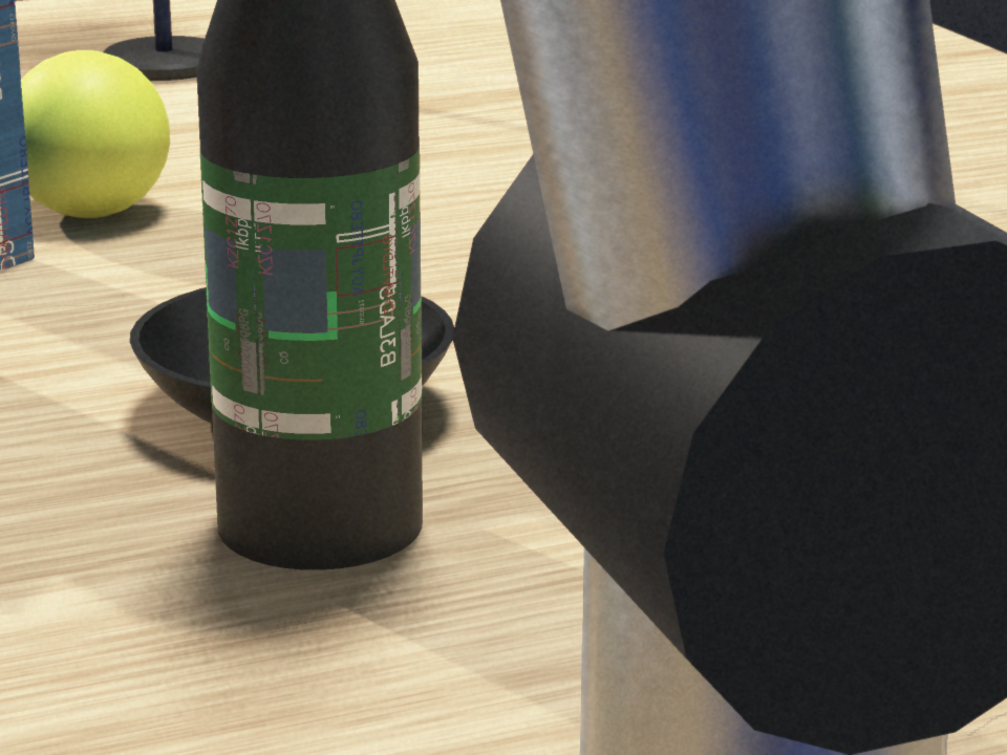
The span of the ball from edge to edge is 6 centimeters.
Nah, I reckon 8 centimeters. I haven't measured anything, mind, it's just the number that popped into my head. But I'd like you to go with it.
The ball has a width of 6 centimeters.
